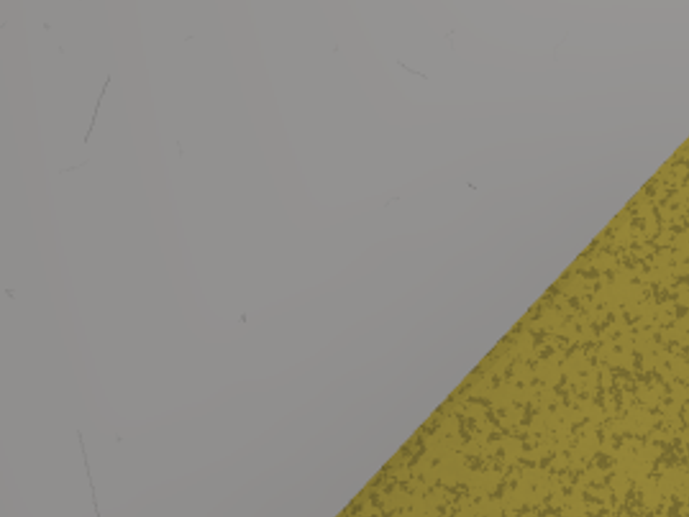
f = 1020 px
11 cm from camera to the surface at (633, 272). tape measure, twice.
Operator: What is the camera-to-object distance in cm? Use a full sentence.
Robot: Measured from the camera, the surface at (633, 272) is 11 cm away.
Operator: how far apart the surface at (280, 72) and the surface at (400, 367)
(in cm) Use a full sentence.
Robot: The segment joining the surface at (280, 72) and the surface at (400, 367) has a length of 4.5 cm.
